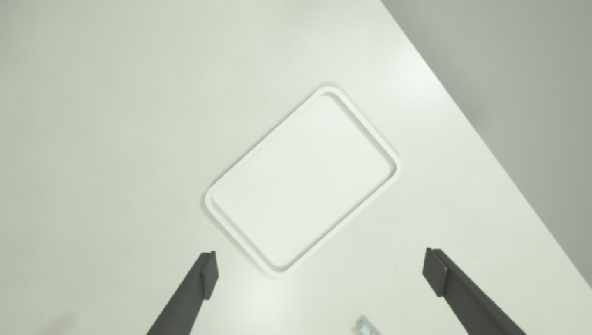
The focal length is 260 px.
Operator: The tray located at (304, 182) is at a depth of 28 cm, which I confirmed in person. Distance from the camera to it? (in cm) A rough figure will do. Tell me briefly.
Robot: Depth: 28 cm.
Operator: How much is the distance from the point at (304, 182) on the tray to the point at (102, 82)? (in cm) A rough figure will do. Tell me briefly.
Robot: 24 cm
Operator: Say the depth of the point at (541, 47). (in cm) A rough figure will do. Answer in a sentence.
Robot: The camera is 86 cm from the point at (541, 47).
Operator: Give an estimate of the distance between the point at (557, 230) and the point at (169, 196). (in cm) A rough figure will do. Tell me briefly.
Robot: 124 cm
